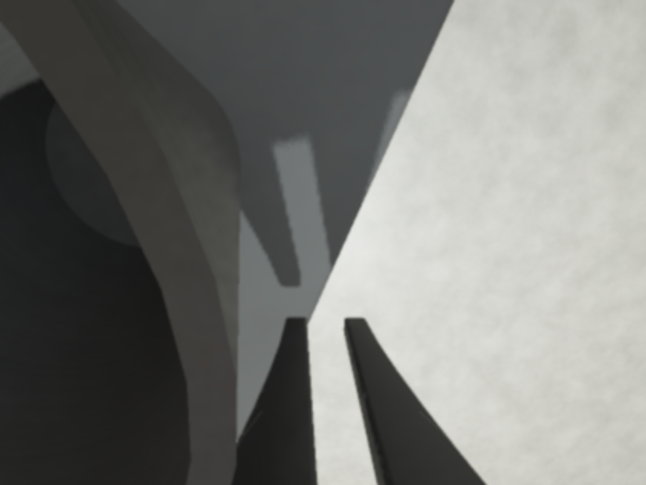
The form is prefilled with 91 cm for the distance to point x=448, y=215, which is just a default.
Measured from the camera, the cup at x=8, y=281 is 8 cm away.
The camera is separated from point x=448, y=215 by 79 cm.
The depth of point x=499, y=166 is 76 cm.
